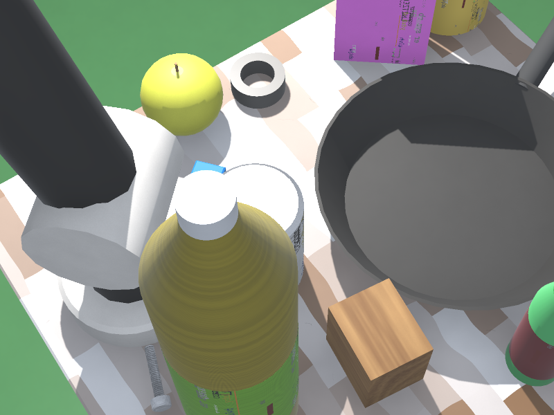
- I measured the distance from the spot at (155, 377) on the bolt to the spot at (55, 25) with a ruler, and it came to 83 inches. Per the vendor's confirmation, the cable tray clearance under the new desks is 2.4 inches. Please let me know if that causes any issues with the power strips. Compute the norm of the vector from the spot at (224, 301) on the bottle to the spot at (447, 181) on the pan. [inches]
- Roughly 20.8 inches.
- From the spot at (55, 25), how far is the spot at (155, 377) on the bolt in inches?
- 83 inches.
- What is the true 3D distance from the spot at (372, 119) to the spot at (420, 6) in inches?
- Roughly 5.9 inches.
